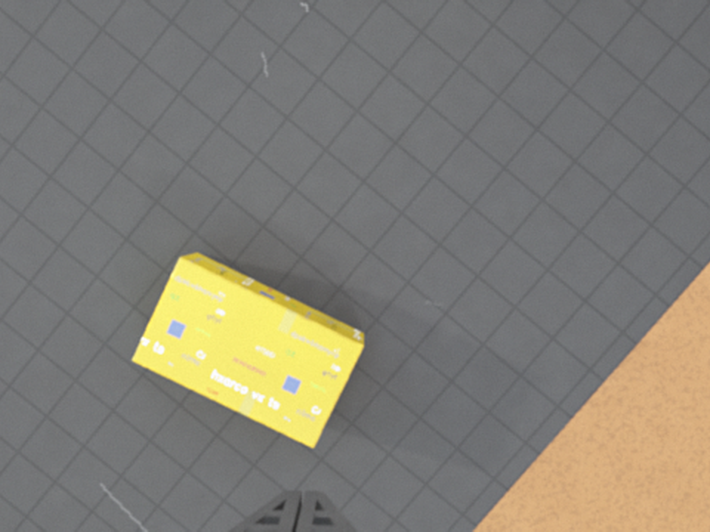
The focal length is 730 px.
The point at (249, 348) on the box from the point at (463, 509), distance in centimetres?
Looks like 12.3 cm.
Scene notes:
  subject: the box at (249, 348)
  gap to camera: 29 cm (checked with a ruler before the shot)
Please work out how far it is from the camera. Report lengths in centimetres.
It's 29 cm.
